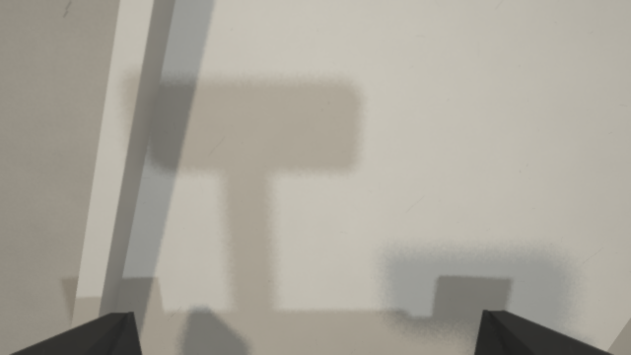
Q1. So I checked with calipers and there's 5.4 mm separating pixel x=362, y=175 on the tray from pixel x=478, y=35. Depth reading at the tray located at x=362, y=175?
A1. 15.1 cm

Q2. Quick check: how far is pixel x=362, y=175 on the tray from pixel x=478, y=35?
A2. I think there's been a mix-up: it looks like 5.4 cm, not 5.4 mm.

